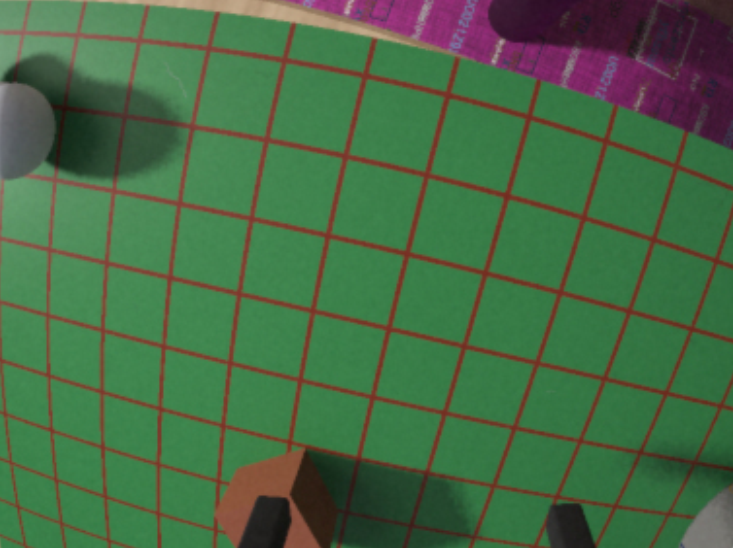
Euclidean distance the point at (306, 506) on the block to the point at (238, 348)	2.2 in.
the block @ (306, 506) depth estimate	6.9 in.
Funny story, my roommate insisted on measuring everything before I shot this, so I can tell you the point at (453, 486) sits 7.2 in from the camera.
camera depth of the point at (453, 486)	7.2 in.
